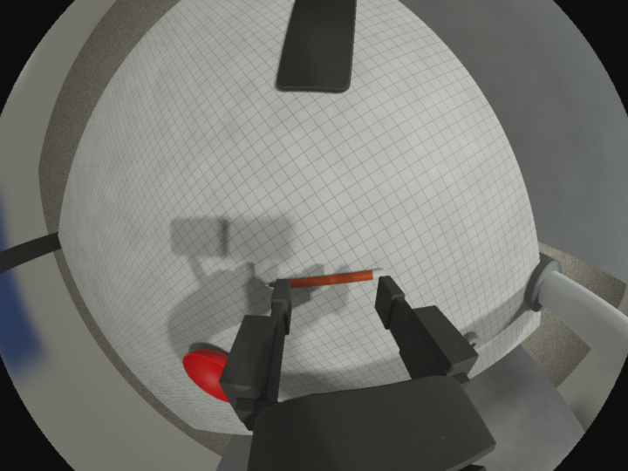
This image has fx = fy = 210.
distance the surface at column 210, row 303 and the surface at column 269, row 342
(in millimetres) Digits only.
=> 230
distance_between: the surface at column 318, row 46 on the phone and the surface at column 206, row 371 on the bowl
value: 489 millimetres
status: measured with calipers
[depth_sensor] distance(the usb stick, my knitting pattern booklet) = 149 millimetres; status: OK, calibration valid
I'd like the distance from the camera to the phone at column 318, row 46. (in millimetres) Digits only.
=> 153
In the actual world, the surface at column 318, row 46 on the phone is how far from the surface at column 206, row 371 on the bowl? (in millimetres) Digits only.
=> 489
